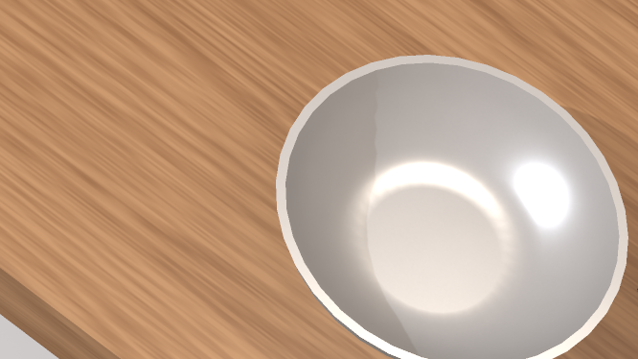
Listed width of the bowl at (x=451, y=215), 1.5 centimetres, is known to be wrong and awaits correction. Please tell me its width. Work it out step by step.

Distance from the camera ~ 75.6 cm
Edges: (323, 88), (577, 342)
Size in pixels = sqrt((577 - 323)**2 + (342 - 88)**2) = 359 px
Focal length ~ 2450 px
Physical size = distance from the camera * size in pixels / focal length = 75.6 * 359 / 2450 = 11.1 cm
